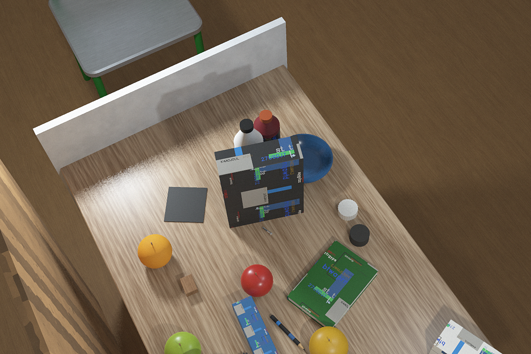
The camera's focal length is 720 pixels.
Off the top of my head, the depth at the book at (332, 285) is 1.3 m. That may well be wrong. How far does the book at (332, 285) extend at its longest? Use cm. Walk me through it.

Distance from the camera ≈ 156.1 cm
Opposite edges: (307, 315), (356, 255)
Apparent size = √((356 - 307)² + (315 - 255)²) = 77 px
Actual size = distance from the camera × apparent size / focal length = 156.1 × 77 / 720 = 16.7 cm
